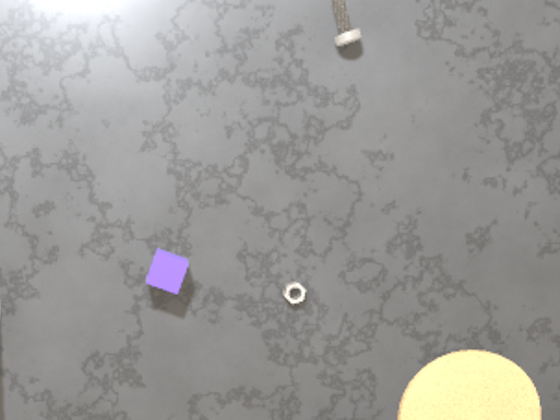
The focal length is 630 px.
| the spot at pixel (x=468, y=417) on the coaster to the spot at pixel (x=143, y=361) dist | 0.227 meters |
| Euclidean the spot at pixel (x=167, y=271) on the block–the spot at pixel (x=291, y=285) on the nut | 0.085 meters |
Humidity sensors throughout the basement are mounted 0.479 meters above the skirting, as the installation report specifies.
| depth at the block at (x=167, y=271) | 0.395 meters |
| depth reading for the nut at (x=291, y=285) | 0.428 meters |
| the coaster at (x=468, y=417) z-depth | 0.462 meters |
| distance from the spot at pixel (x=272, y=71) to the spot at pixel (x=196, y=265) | 0.135 meters |
